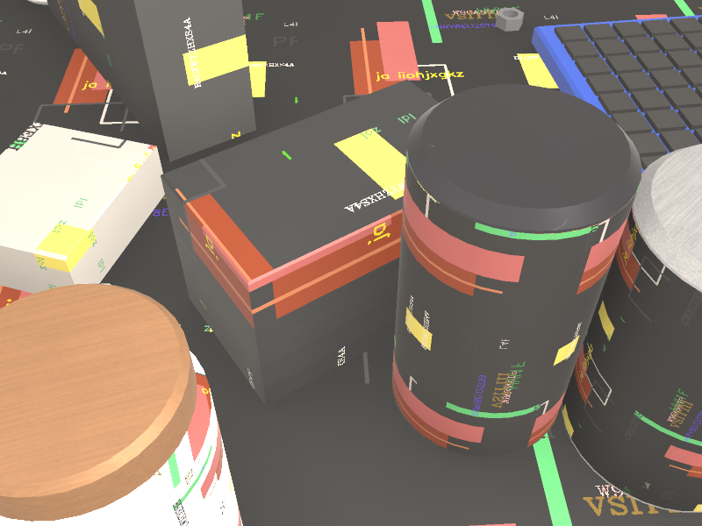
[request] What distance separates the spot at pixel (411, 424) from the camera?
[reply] roughly 28.1 cm
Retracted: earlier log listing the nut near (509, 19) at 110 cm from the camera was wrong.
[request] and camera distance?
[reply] roughly 49 cm
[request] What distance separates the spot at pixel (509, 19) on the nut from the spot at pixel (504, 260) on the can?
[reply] roughly 33.8 cm
